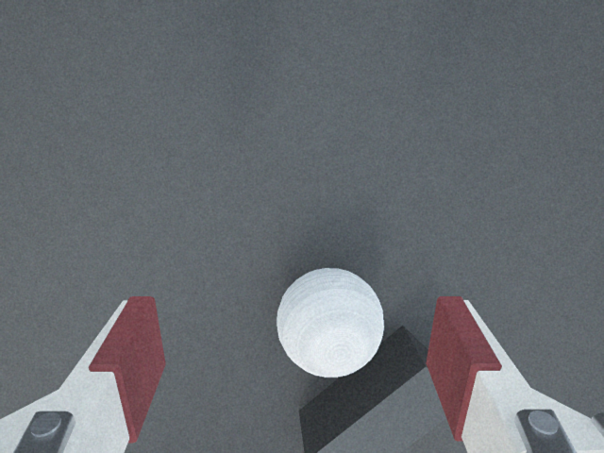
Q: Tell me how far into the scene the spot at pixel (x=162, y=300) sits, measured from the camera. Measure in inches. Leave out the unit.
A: 7.6
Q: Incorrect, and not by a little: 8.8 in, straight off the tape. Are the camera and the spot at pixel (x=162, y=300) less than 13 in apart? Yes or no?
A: Yes
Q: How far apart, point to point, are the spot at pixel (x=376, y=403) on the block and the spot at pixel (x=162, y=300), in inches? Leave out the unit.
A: 4.8
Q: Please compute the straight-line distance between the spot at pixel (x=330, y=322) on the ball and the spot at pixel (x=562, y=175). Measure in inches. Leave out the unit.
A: 5.6
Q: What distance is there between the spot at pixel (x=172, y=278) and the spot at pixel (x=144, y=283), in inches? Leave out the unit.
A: 0.5
